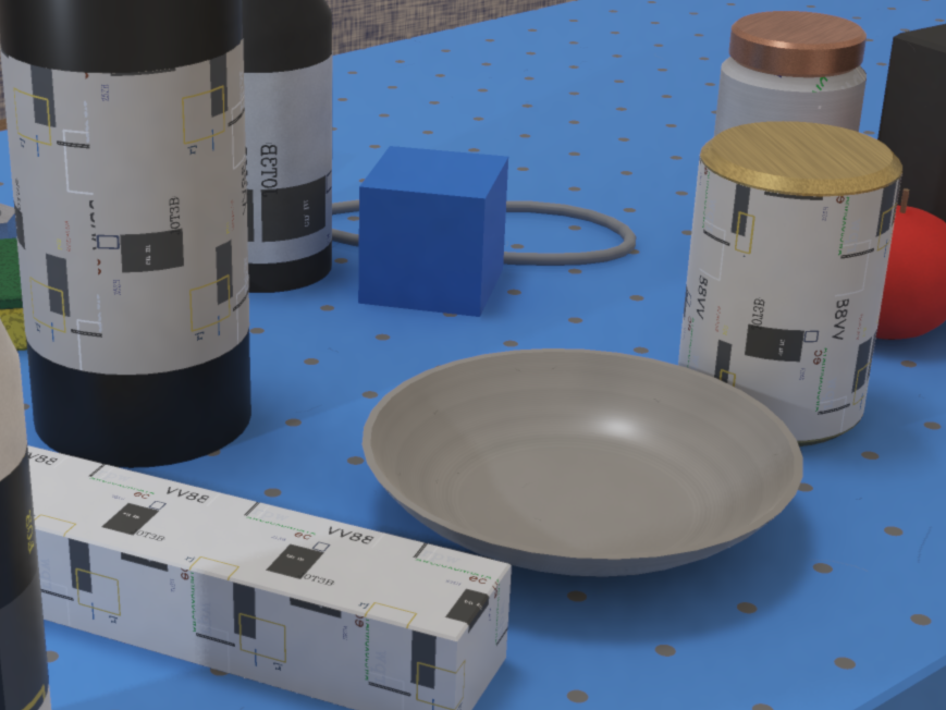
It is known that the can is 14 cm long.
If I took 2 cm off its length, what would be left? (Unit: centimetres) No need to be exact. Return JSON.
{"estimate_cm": 12}
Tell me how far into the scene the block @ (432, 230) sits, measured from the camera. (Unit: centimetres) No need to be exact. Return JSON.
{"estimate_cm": 99}
